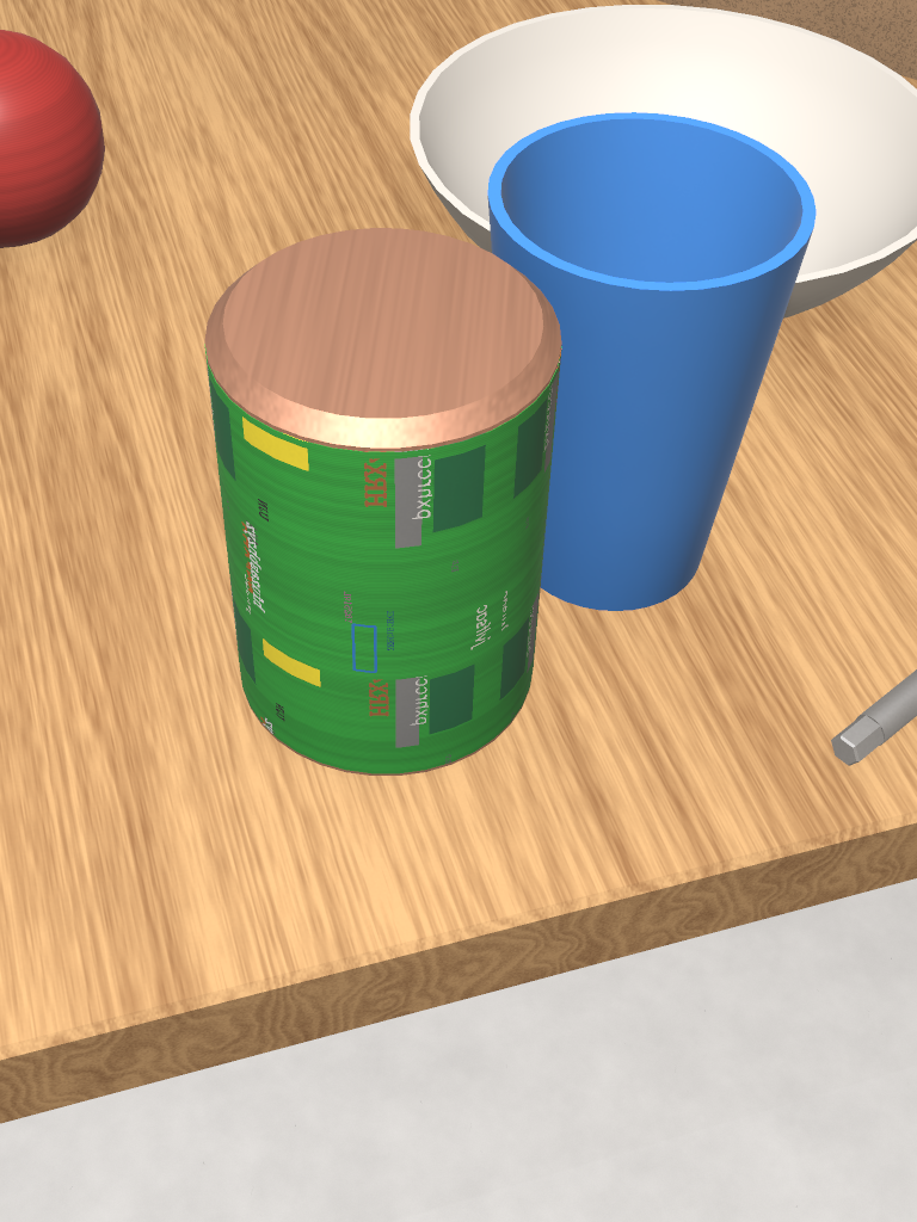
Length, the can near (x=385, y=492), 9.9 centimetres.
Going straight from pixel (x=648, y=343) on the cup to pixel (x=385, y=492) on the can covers 5.9 centimetres.
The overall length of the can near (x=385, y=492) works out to 9.9 centimetres.
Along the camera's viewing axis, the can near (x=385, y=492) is 25 centimetres out.
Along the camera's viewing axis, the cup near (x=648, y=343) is 27.8 centimetres out.
